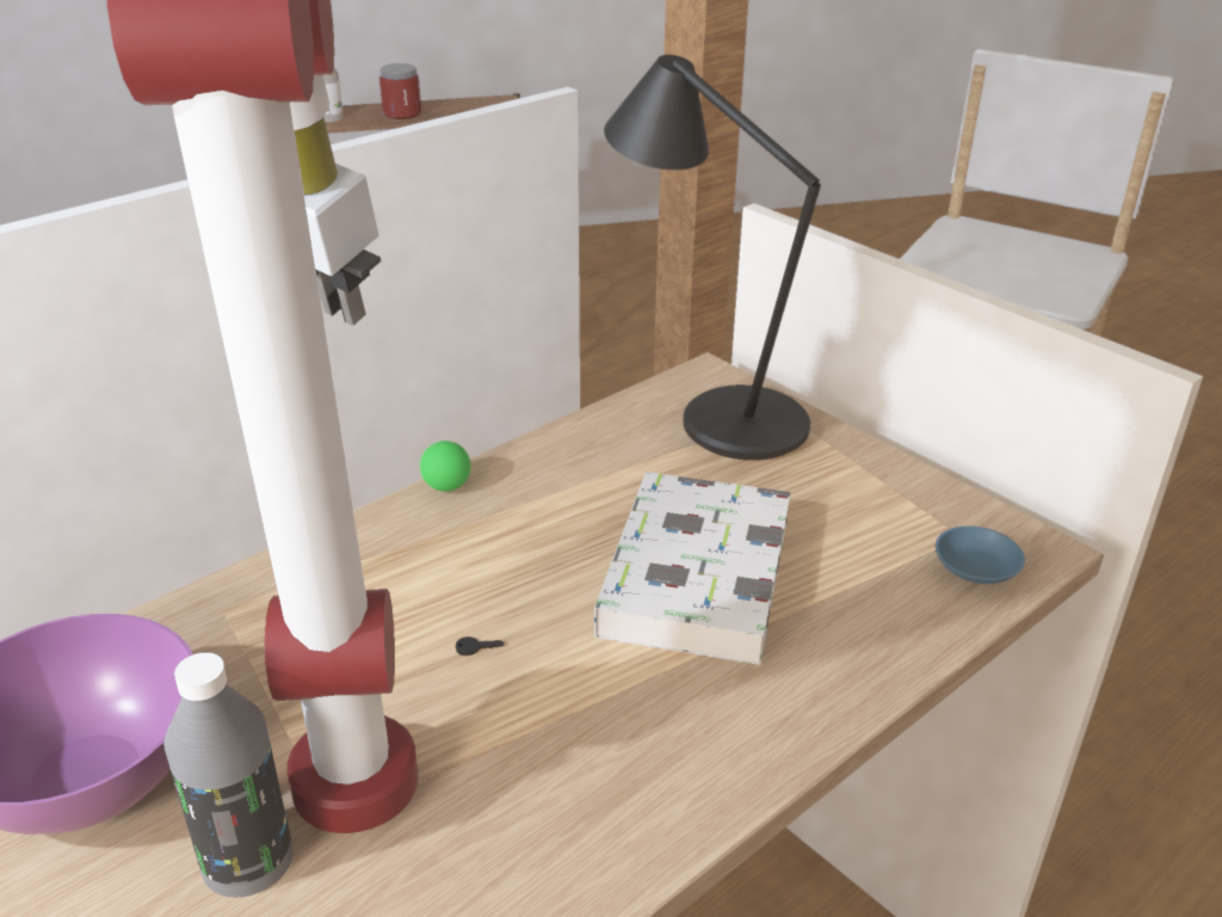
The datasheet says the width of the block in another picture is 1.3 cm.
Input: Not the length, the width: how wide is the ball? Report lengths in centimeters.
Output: I'd say 5.2 cm.
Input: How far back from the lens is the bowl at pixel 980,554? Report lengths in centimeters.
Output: About 116.1 cm from the camera.
